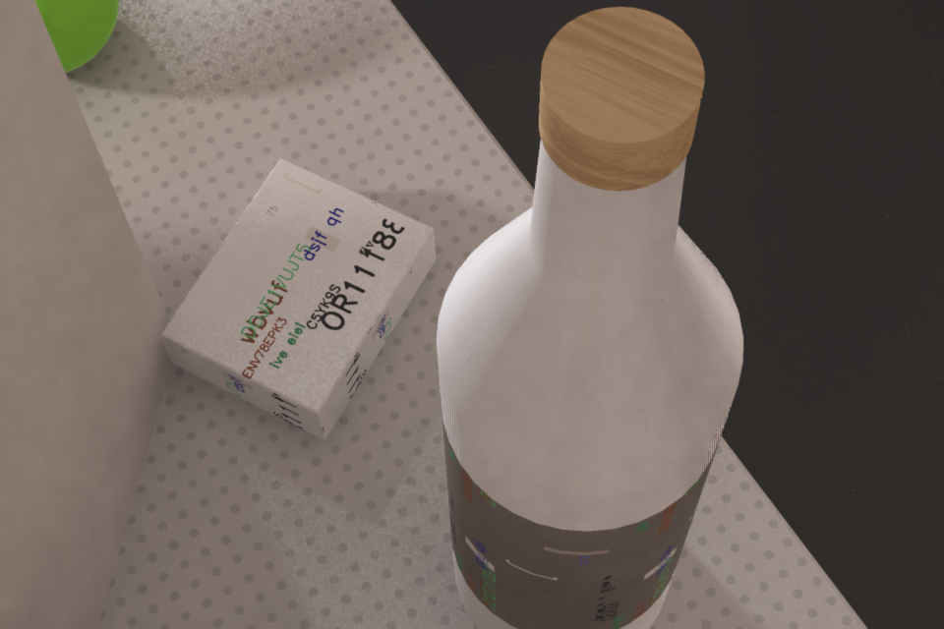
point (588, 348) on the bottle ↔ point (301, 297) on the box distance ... 25 centimeters
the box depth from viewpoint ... 58 centimeters
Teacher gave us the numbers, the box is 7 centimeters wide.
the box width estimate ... 7 centimeters
